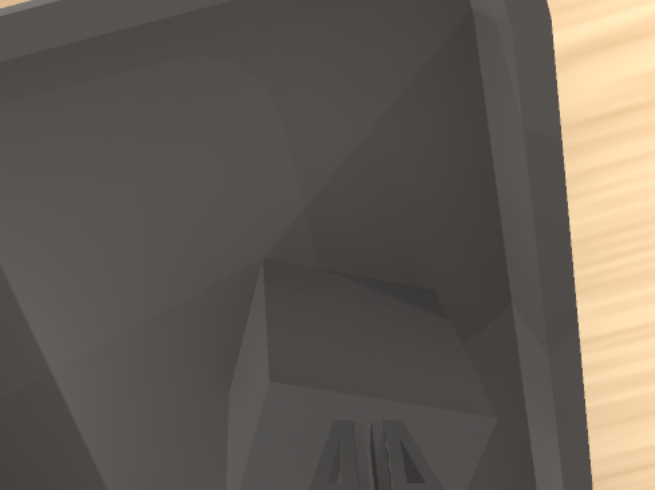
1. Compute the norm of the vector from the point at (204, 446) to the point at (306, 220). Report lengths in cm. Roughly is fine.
Estimated: 8 cm.
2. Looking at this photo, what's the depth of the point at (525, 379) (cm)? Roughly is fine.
Maybe 20 cm.
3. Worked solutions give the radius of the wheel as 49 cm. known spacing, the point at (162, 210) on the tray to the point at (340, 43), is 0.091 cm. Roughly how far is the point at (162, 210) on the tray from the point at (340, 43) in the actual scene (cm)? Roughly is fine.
Roughly 6 cm. The 0.091 cm figure must have the wrong number or unit.
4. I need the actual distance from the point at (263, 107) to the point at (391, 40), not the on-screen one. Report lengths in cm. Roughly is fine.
About 3 cm apart.
